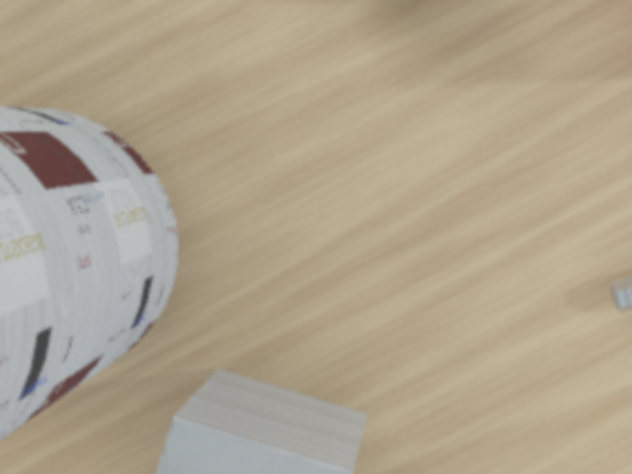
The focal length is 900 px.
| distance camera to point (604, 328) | 24cm |
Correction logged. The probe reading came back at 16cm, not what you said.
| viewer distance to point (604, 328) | 16cm |
